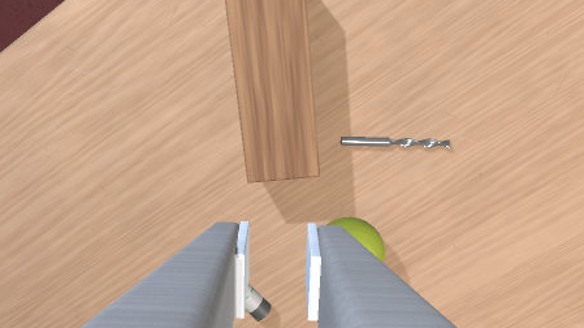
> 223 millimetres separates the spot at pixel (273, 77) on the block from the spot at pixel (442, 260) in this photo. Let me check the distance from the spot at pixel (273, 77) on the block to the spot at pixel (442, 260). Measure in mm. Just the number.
223
